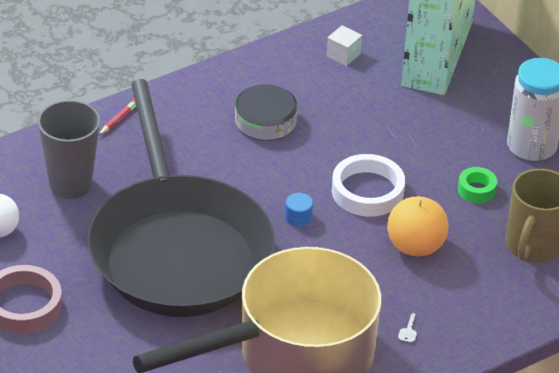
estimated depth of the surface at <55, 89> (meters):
4.76
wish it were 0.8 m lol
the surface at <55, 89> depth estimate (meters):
4.76
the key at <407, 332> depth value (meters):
3.08
